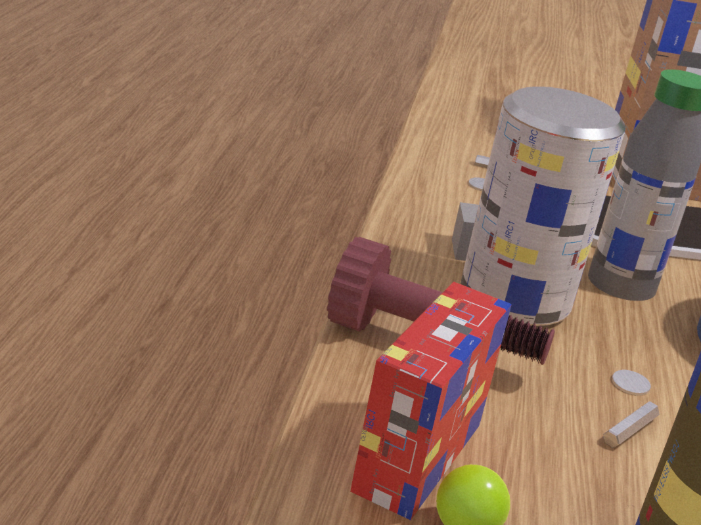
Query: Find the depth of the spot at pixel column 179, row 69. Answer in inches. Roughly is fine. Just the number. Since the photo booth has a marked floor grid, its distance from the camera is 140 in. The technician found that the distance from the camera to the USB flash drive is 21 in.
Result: 140
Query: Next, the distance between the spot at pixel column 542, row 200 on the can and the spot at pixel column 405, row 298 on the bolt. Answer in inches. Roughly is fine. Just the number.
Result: 5
